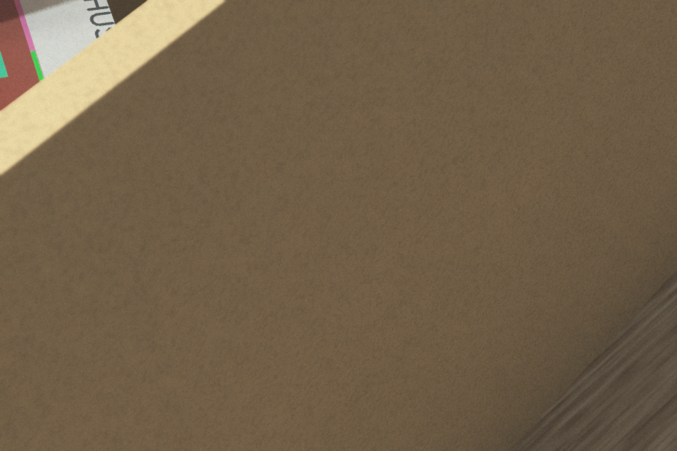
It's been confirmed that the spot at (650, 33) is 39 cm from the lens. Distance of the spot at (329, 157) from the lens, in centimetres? about 30 cm
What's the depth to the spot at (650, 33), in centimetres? 39 cm
